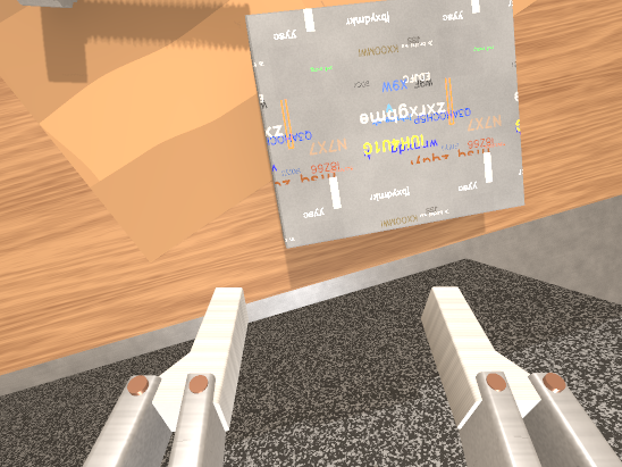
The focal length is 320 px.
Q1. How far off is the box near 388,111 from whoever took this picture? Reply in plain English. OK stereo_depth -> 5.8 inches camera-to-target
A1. It's 5.8 inches.

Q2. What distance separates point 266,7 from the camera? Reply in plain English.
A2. 7 inches from the camera.

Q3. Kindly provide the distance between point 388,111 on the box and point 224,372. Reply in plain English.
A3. 4.9 inches

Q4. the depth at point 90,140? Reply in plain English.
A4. Depth: 6.9 inches.

